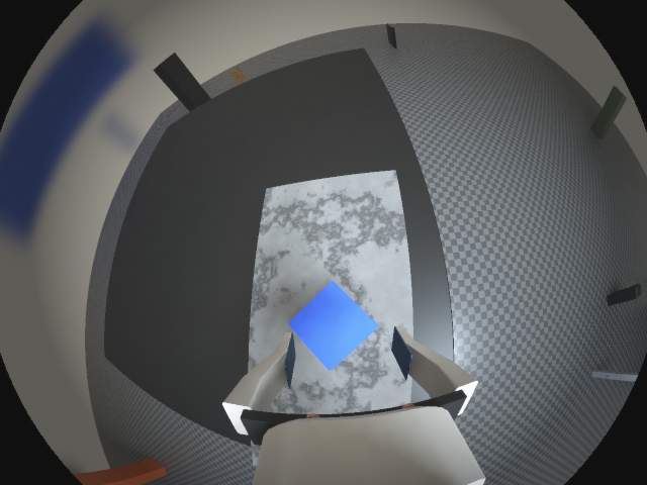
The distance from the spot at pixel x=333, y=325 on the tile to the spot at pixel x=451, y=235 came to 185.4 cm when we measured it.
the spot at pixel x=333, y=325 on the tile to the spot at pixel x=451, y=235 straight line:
185.4 cm
